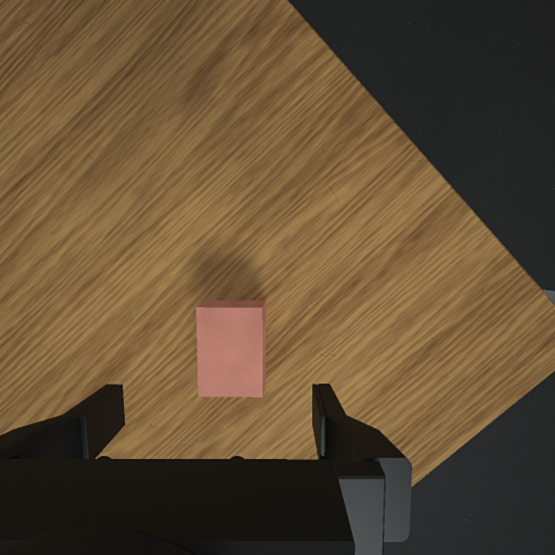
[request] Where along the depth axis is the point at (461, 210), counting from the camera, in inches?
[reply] 7.4 inches
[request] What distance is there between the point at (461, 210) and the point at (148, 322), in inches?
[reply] 8.7 inches
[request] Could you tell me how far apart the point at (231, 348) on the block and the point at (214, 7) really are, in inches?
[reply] 8.4 inches
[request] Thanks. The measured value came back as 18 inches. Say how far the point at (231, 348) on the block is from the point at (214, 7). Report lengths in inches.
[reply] 18 inches
